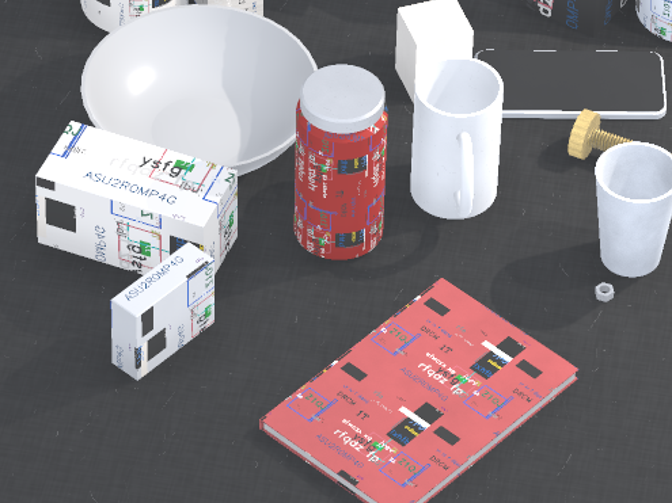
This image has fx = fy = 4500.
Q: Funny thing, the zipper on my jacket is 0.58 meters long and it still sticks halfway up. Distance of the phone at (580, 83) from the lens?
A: about 3.59 meters
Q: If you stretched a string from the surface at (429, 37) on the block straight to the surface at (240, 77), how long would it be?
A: about 0.16 meters
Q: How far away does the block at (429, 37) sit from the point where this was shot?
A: about 3.54 meters
